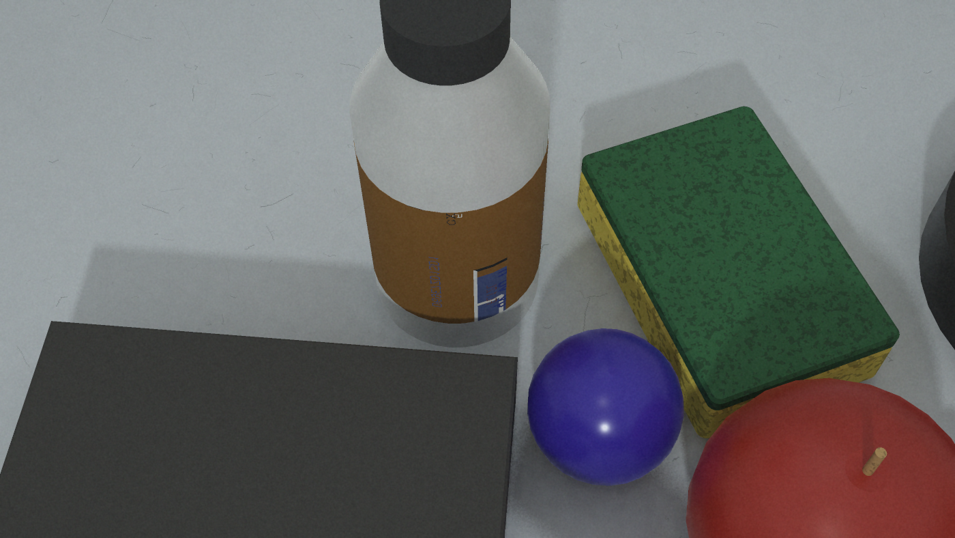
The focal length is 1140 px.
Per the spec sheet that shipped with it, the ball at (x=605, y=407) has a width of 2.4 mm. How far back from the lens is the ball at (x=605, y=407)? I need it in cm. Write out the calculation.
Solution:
2.4 mm can't be right, so I'll go by the picture.
Actual size ≈ 4.1 cm
Endpoints: (549, 351), (660, 462)
Size in the image = √((660 - 549)² + (462 - 351)²) = 157 px
Distance from the camera = focal length · actual size / size in the image = 1140 · 4.1 / 157 = 29.8 cm
